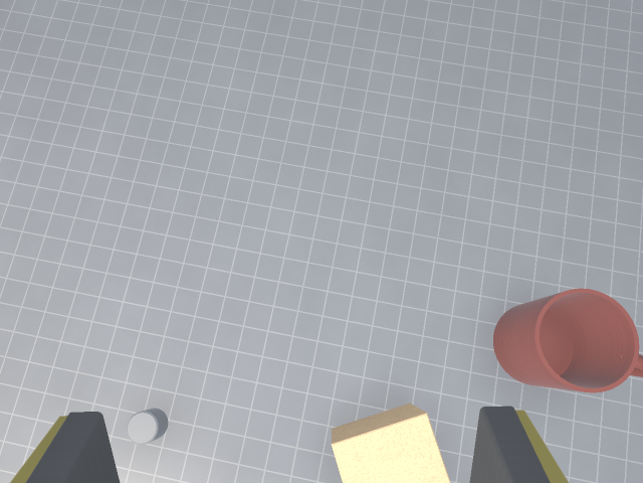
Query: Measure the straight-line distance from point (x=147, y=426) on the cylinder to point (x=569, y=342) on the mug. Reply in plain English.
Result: That's roughly 36.2 centimeters.
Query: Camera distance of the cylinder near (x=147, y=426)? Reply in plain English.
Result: Depth: 41.2 centimeters.
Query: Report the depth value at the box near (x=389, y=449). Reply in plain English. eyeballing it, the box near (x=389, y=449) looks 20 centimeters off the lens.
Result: Somewhere near 35.1 centimeters.
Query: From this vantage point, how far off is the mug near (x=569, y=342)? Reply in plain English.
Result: Somewhere near 44.1 centimeters.
